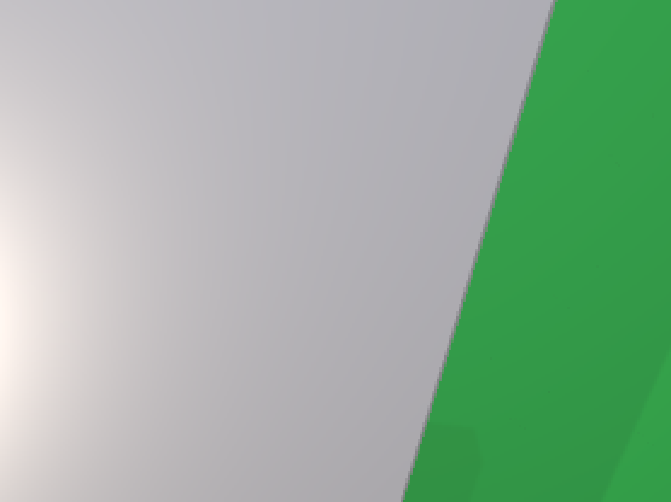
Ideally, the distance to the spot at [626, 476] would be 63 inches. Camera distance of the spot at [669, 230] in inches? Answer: 42.7 inches
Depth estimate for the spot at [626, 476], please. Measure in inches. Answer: 47.7 inches
